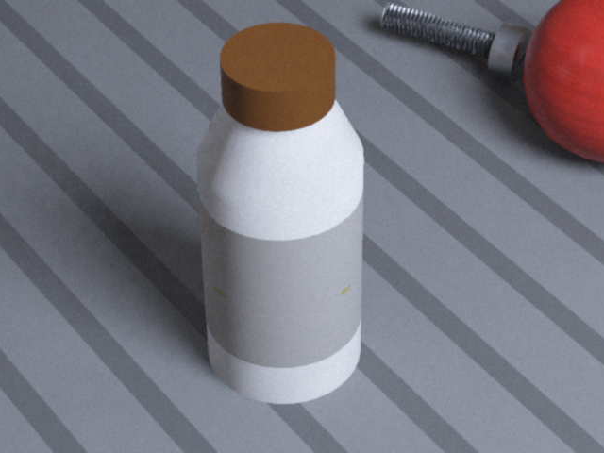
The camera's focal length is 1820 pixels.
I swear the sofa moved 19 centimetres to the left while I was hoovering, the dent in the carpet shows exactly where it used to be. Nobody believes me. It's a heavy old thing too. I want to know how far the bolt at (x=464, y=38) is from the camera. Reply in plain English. Looks like 63.6 centimetres.
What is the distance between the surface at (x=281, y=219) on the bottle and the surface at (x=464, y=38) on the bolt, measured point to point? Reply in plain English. My estimate is 18.2 centimetres.
